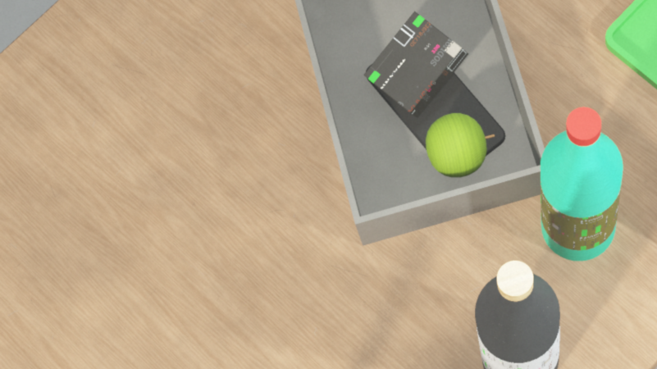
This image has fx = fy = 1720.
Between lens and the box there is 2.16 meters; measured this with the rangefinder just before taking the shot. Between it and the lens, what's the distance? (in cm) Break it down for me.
Depth ≈ 216.0 cm (given)
Answer: 216.0 cm
